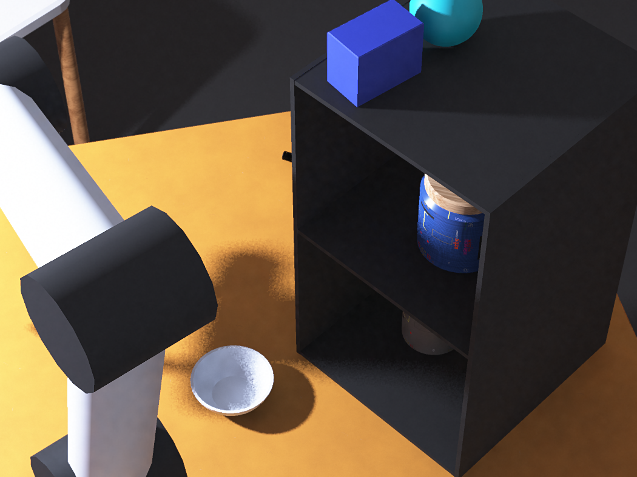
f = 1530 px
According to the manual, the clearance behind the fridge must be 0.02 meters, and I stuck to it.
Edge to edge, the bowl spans 0.09 meters.
